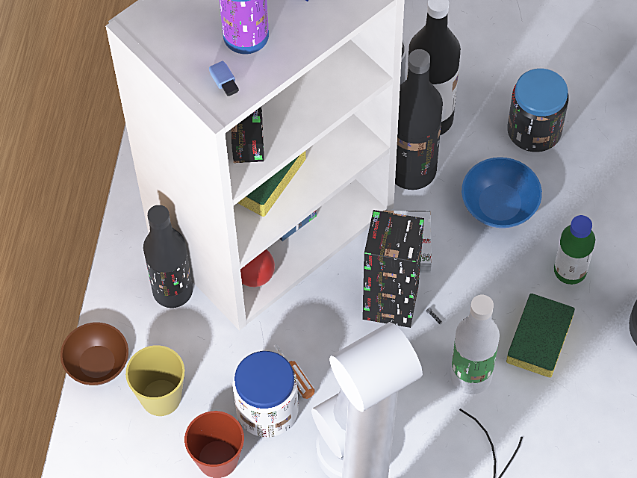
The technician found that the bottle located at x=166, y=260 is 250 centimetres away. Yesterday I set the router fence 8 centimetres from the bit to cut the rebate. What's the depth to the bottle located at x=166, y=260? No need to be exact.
The bottle located at x=166, y=260 is at a depth of 250 centimetres.
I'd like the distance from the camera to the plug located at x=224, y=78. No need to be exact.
The depth of the plug located at x=224, y=78 is 214 centimetres.
